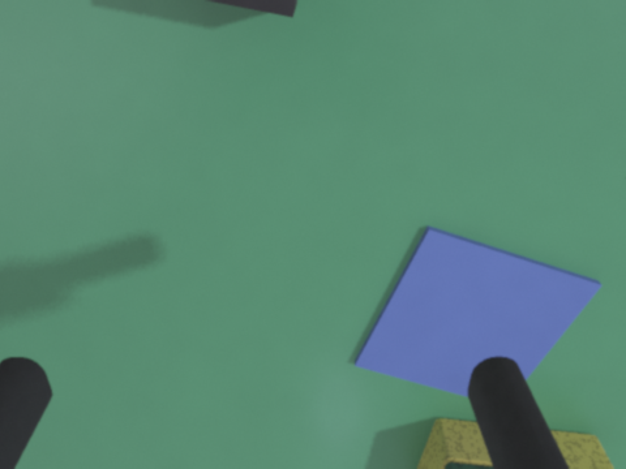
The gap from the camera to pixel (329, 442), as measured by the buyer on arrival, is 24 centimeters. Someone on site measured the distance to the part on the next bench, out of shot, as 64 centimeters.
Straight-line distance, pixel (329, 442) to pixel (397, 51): 18 centimeters.
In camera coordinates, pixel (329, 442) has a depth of 24 centimeters.
